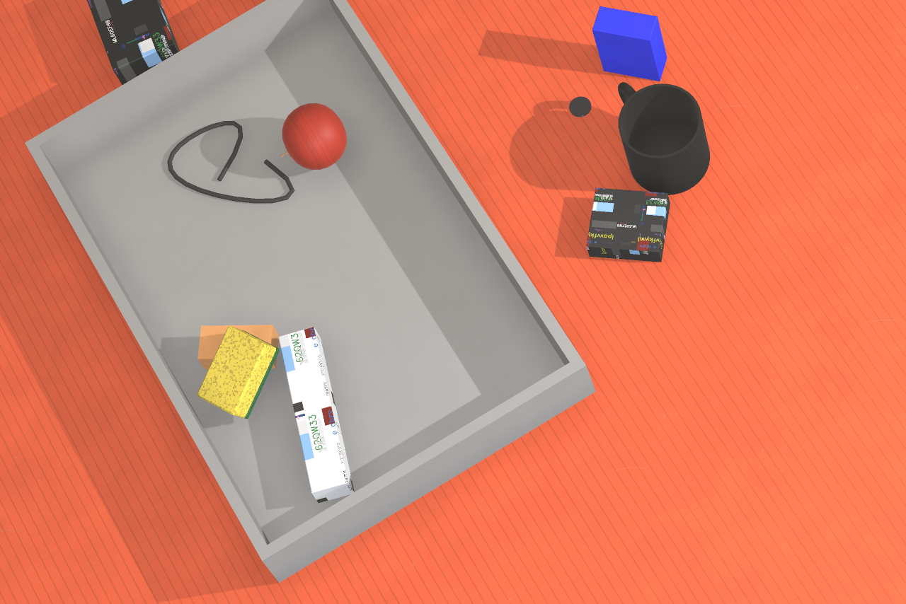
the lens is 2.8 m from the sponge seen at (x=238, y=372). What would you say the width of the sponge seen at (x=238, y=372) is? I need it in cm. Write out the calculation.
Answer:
Depth = 280.0 cm (your figure)
Opposite edges: (212, 360), (263, 384)
Size in pixels = sqrt((263 - 212)^2 + (384 - 360)^2) = 56 px
Focal length ≈ 2790 px
Physical size = depth * size in pixels / focal length = 280.0 * 56 / 2790 = 5.6 cm
